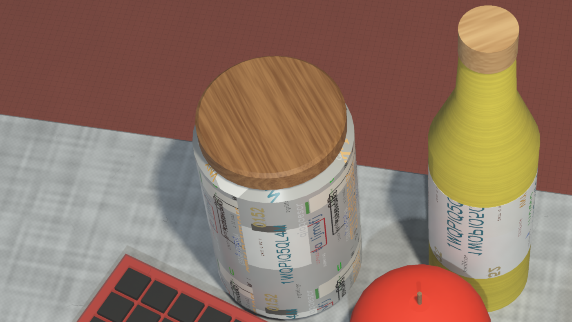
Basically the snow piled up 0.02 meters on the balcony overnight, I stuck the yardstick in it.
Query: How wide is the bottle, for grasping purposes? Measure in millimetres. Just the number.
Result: 59
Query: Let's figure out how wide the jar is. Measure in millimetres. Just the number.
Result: 87
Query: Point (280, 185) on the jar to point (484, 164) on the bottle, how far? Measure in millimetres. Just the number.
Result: 108
